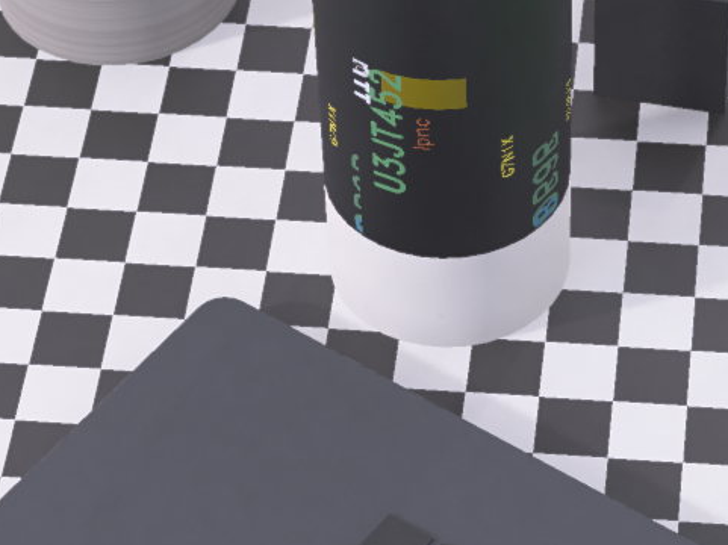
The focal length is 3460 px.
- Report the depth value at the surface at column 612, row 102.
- That's 114.1 centimeters.
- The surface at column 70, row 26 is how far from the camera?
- That's 115.2 centimeters.
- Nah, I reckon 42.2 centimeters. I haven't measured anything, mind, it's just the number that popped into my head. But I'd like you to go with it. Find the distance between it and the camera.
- Maybe 115.2 centimeters.
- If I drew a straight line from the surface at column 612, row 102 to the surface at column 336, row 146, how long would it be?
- They're about 14.3 centimeters apart.
